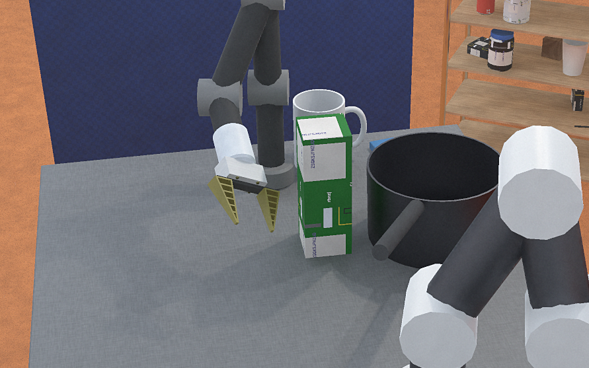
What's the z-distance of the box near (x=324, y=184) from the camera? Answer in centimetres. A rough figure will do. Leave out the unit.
150

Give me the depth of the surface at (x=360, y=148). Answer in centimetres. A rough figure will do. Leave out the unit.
183

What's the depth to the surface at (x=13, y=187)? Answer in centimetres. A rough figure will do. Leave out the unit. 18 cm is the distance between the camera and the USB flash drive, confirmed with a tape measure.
332

